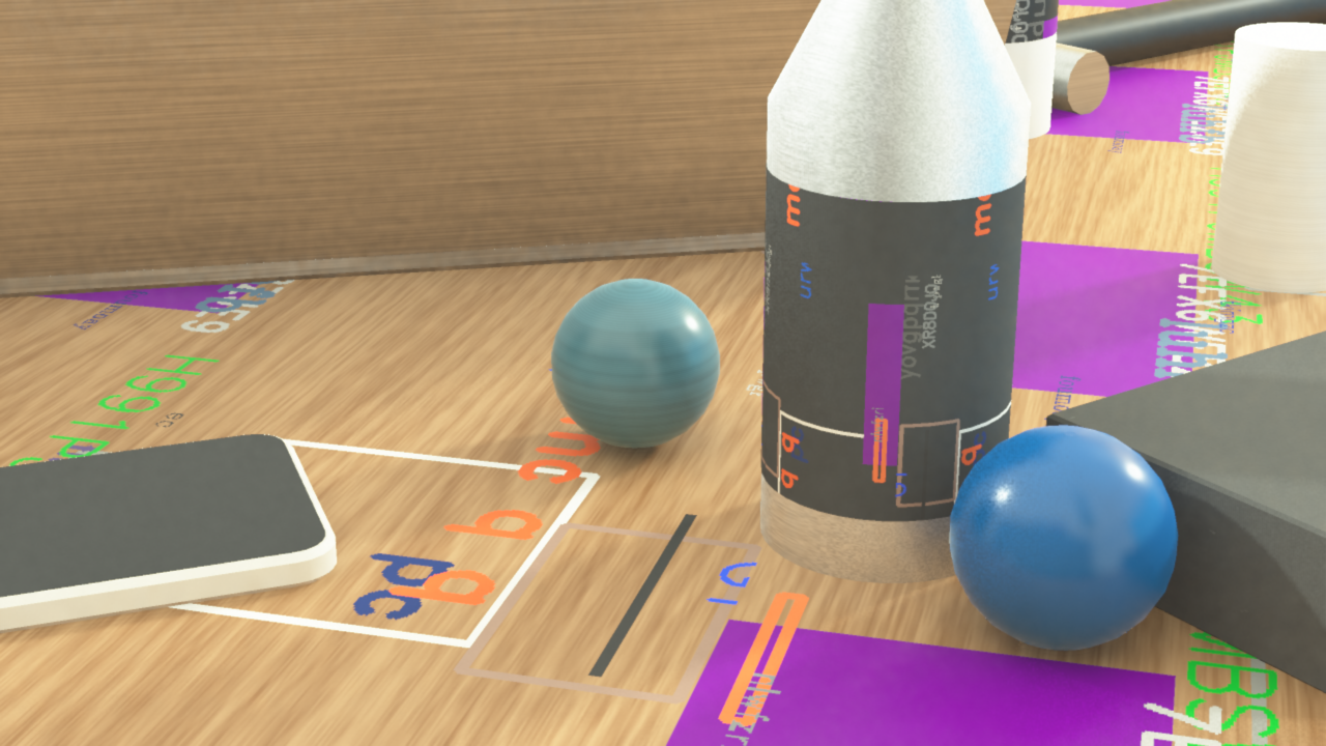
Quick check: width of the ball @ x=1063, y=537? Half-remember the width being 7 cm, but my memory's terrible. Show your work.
Depth ≈ 39.3 cm
Edge pixels: (949, 538), (1177, 538)
Size in pixels = 1177 - 949 = 228 px
Focal length ≈ 1970 px
Physical size = depth * size in pixels / focal length = 39.3 * 228 / 1970 = 4.5 cm
